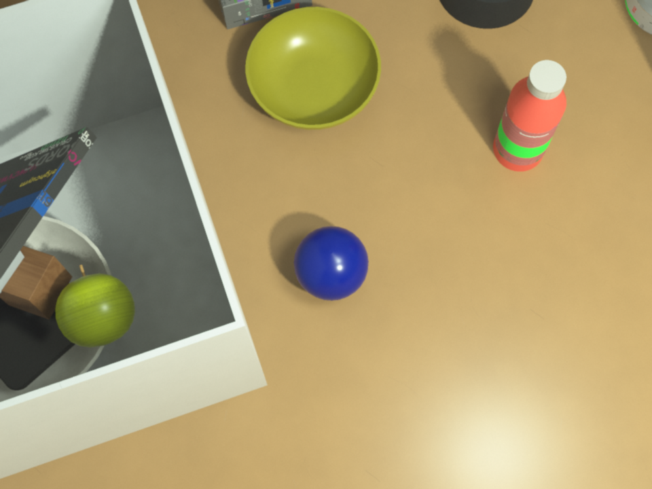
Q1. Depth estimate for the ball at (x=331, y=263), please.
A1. 860 millimeters.

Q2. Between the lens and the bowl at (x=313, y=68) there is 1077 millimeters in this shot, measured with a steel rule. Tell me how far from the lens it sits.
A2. 1077 millimeters.

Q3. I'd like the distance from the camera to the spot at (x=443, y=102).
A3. 1067 millimeters.

